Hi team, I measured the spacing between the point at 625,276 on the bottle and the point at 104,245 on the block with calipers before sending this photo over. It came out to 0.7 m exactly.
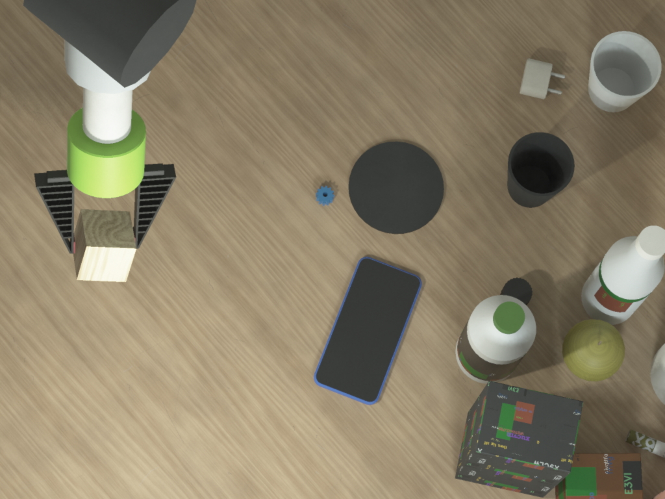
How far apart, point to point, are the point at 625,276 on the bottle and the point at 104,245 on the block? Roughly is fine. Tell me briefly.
It comes to 0.7 m.
